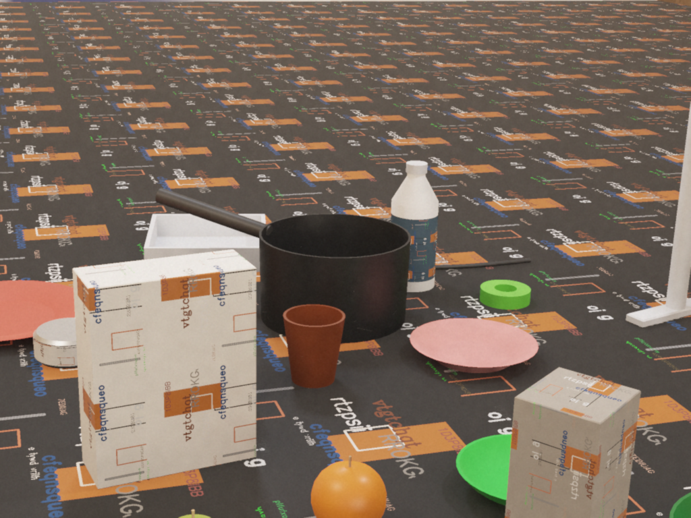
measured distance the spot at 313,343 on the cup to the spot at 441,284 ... 42 cm
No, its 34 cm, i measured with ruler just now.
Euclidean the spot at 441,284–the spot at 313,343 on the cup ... 34 cm
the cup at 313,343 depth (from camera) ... 101.9 cm
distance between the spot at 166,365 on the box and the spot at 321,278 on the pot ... 30 cm
